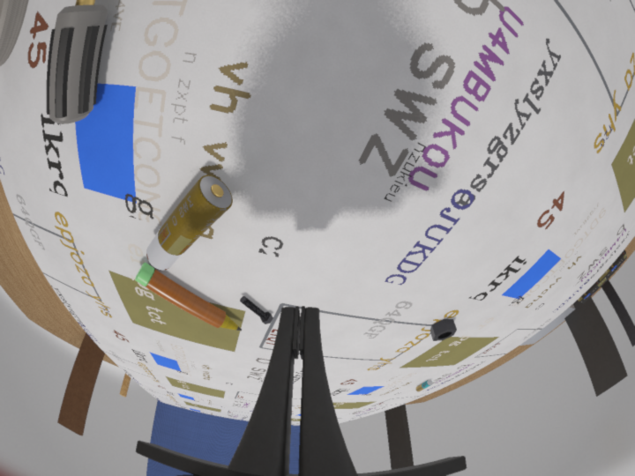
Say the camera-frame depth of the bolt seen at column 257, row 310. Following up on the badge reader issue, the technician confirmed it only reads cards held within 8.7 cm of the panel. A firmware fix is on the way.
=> About 18.9 cm
